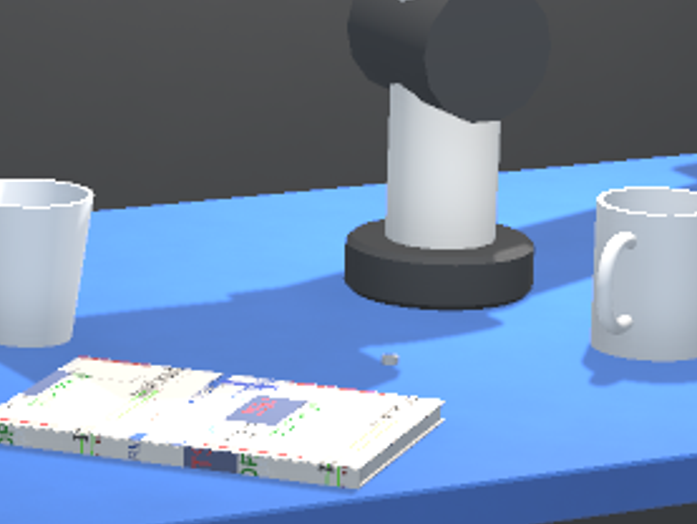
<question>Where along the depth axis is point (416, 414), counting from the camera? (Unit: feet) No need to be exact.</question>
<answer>Point (416, 414) is at a depth of 10 ft.</answer>
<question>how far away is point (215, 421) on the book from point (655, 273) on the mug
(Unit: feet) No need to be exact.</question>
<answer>The segment joining point (655, 273) on the mug and point (215, 421) on the book has a length of 1 ft.</answer>
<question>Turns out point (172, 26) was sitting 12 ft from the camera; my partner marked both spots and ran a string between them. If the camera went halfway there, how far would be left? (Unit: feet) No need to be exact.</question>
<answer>That would be 6 ft.</answer>
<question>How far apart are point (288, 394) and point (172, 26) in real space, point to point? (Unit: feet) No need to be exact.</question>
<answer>Taking depth into account, point (288, 394) and point (172, 26) are 2 ft apart.</answer>
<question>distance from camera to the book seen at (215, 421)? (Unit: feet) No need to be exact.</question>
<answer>The camera sees the book seen at (215, 421) at a depth of 10 ft.</answer>
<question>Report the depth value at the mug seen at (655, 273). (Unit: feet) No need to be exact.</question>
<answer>The depth of the mug seen at (655, 273) is 11 ft.</answer>
